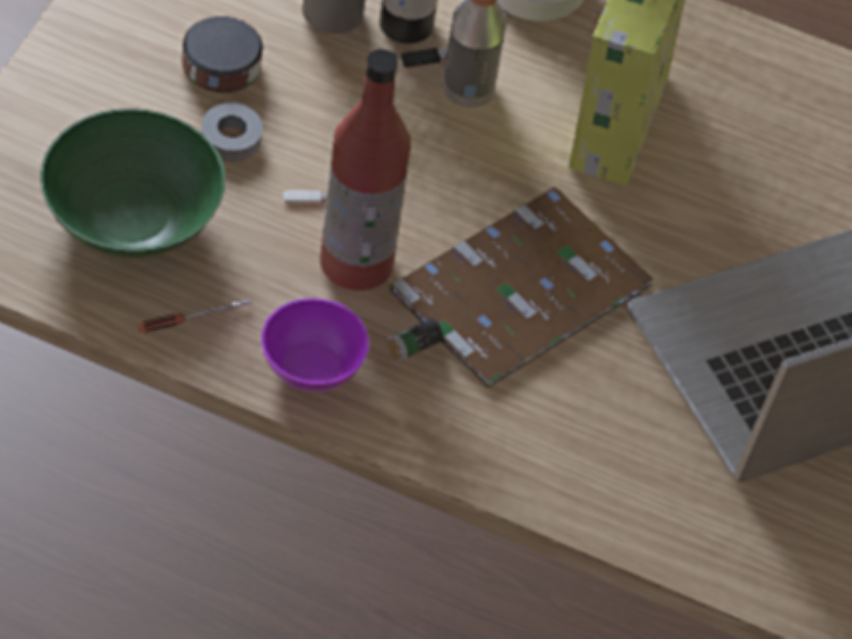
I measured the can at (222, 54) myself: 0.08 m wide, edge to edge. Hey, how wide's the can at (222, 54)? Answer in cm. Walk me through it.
Actual span ≈ 8.0 cm (given)
There's nothing to calculate: the width is 8.0 cm.
